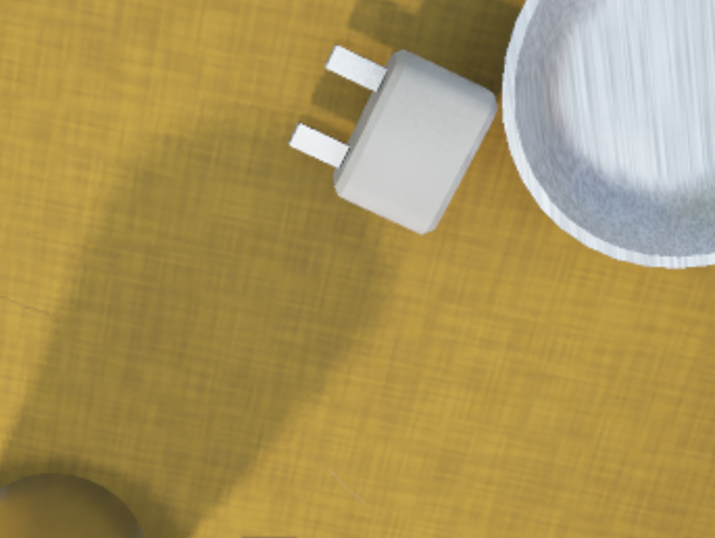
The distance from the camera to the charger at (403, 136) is 29.7 cm.
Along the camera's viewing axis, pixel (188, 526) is 35 cm out.
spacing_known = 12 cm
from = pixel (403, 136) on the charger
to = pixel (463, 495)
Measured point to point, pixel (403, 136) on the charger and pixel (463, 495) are 12 cm apart.
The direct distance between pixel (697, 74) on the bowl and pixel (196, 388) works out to 16.6 cm.
